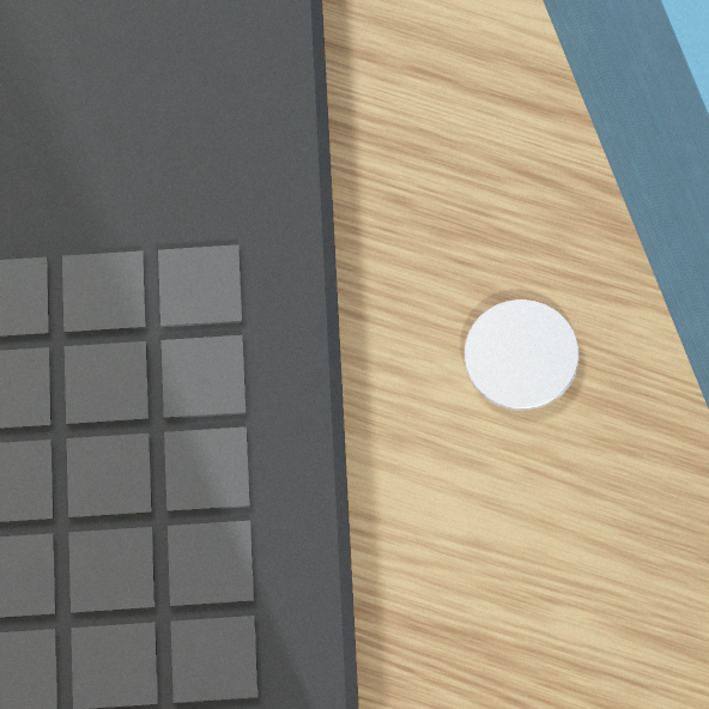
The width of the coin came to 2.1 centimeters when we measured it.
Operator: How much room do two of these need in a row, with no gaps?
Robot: 4.2 centimeters.
